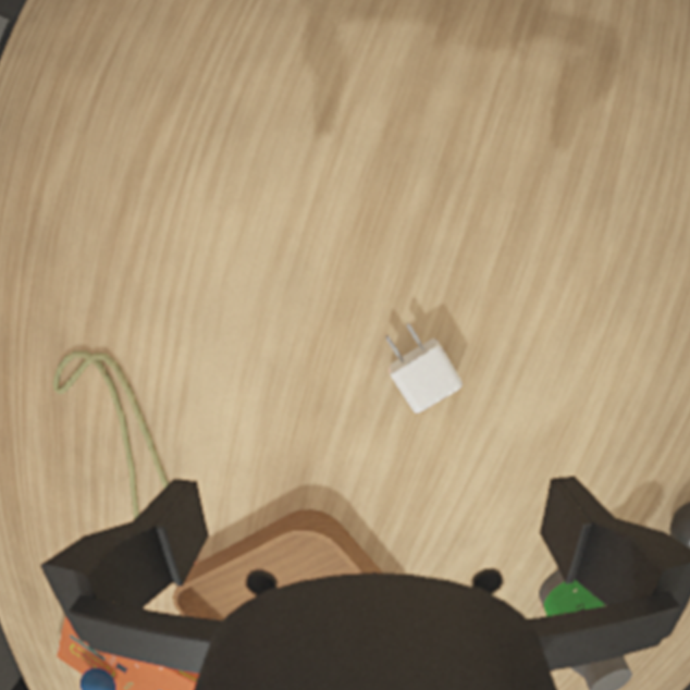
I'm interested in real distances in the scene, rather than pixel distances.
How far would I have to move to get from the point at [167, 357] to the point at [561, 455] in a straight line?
25.4 cm.
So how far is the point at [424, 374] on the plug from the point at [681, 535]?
22.9 cm.
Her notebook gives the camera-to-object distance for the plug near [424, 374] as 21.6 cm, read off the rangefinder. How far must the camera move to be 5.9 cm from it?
15.7 cm.
